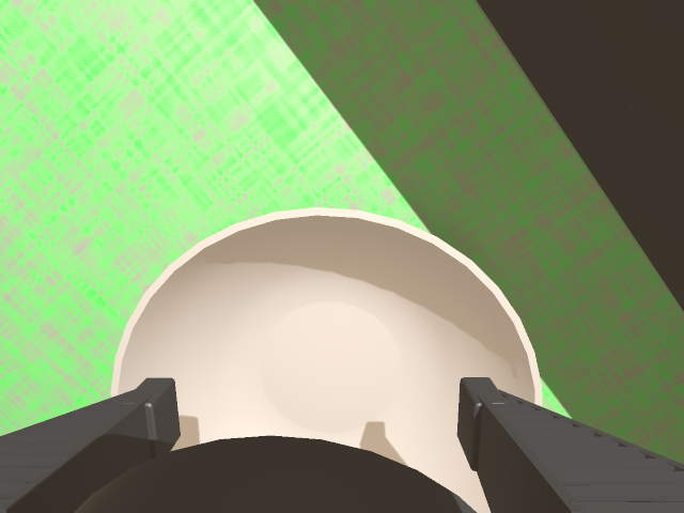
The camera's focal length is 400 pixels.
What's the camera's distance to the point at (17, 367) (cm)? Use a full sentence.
The distance from the camera to the point at (17, 367) is 22.2 cm.
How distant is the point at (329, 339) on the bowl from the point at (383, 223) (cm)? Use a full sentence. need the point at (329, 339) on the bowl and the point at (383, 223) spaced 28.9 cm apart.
The vector from the point at (329, 339) on the bowl to the point at (383, 223) has a length of 8.5 cm.
